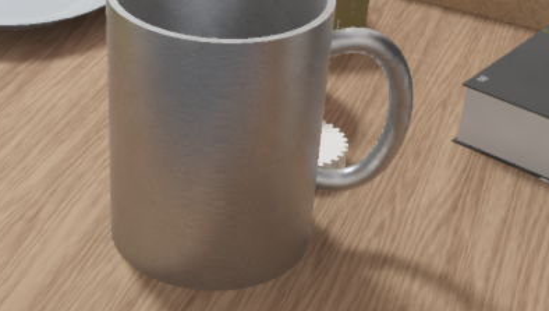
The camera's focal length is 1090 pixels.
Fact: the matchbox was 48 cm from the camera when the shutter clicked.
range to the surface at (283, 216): 43.1 cm
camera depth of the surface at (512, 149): 53.1 cm
